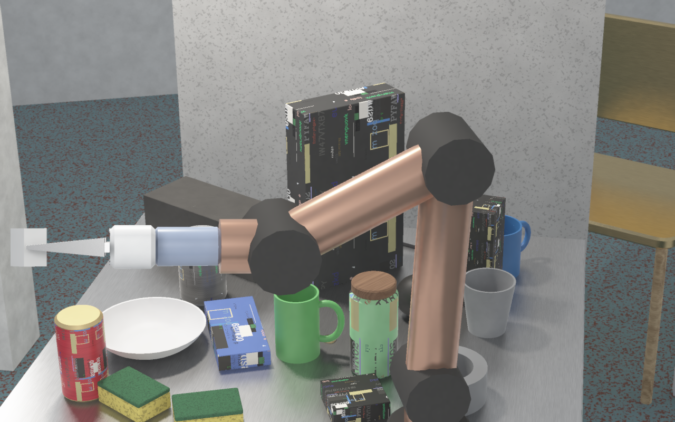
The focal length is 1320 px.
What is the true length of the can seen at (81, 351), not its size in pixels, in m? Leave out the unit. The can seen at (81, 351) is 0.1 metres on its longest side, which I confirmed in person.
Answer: 0.1
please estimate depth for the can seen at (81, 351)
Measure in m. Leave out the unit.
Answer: 1.33
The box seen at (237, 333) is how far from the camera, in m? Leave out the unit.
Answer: 1.45
